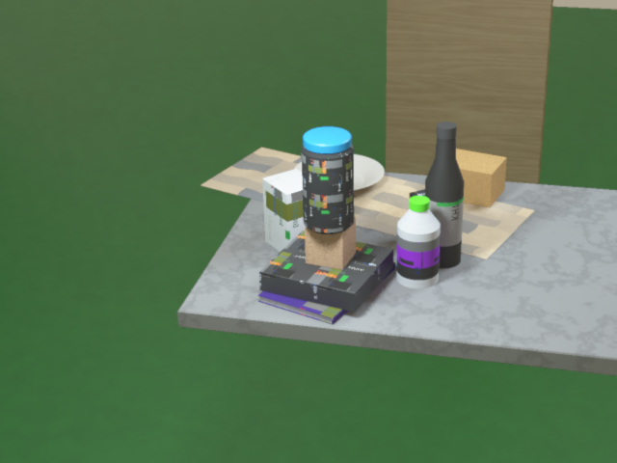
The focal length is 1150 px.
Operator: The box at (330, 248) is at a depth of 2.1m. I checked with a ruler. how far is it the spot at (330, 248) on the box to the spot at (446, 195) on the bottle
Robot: 0.24m
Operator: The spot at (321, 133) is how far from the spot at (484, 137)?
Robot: 2.28m
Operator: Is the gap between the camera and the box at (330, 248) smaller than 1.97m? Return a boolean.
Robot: false
